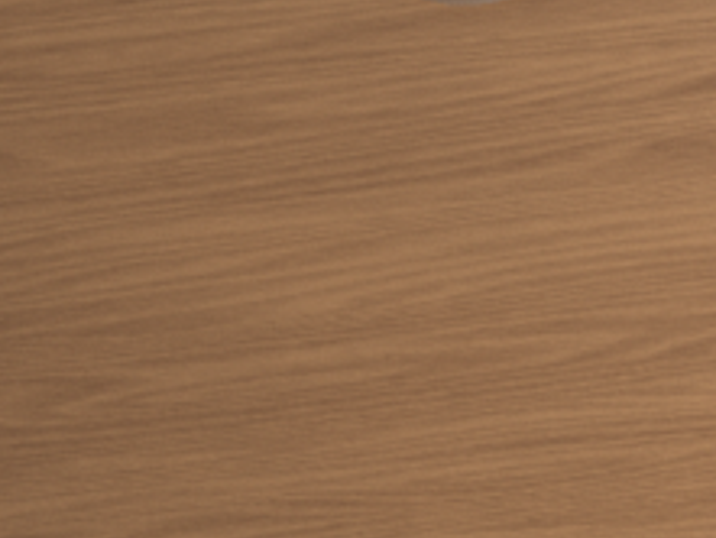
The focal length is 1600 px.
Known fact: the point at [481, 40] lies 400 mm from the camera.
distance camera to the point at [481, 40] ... 400 mm
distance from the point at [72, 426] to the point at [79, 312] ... 38 mm
